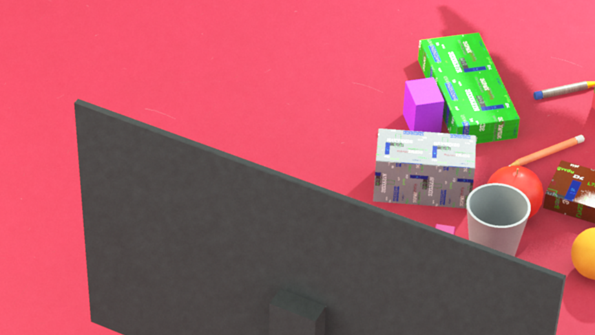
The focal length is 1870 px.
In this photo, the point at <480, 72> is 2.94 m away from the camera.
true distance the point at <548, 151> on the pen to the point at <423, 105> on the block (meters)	0.2
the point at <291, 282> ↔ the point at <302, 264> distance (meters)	0.04
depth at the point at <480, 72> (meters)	2.94
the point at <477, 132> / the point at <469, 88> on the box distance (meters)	0.09
